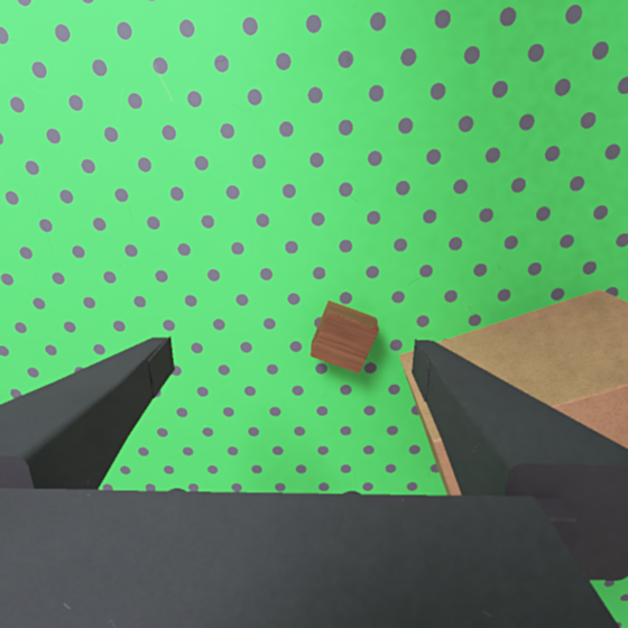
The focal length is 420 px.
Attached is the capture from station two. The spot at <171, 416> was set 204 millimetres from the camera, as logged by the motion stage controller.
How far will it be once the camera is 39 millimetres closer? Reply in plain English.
It works out to 165 millimetres.
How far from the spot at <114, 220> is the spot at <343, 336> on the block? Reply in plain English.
106 millimetres
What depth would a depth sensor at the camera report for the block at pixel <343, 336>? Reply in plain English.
171 millimetres from the camera.
